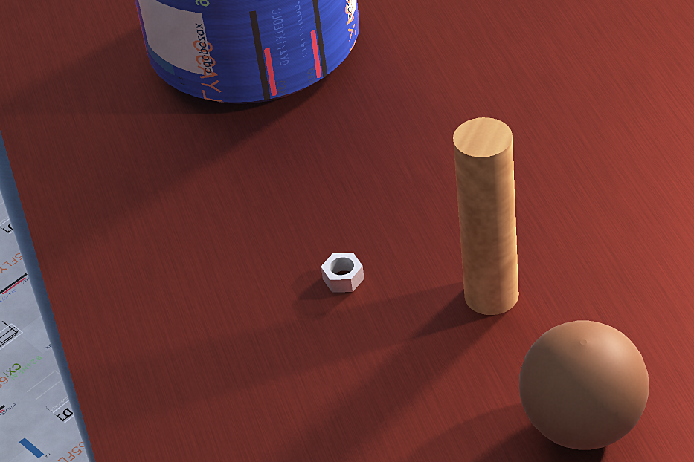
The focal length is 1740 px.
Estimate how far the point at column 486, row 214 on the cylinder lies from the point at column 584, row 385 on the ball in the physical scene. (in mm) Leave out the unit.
69
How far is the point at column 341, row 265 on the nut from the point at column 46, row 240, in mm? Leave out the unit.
113
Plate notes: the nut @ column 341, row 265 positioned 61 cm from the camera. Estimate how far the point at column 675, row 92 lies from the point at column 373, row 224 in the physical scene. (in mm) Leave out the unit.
130
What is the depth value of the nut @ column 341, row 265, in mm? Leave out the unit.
610
